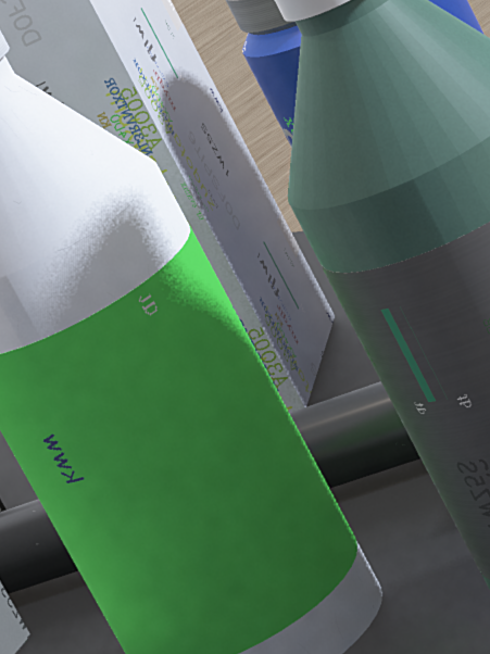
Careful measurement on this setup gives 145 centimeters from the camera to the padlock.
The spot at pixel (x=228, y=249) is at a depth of 96 centimeters.
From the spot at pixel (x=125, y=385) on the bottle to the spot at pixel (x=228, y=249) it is 21 centimeters.
